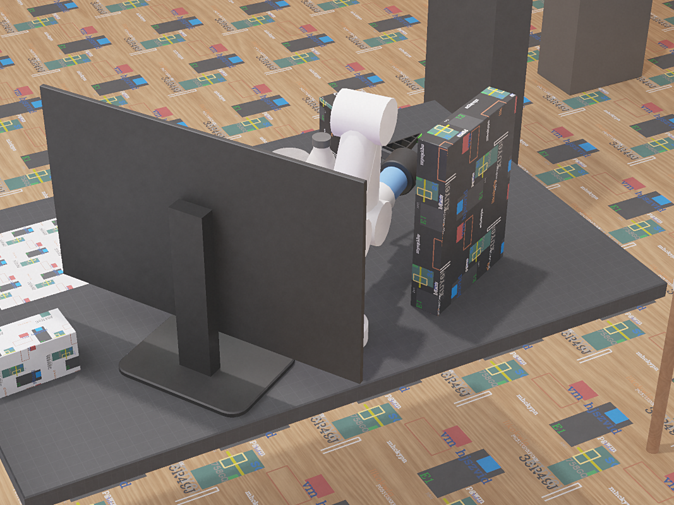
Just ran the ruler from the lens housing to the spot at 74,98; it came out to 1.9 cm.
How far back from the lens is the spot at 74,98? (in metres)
Roughly 1.88 m. The 1.9 cm figure must have the wrong number or unit.
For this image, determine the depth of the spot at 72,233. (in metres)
2.02 m.
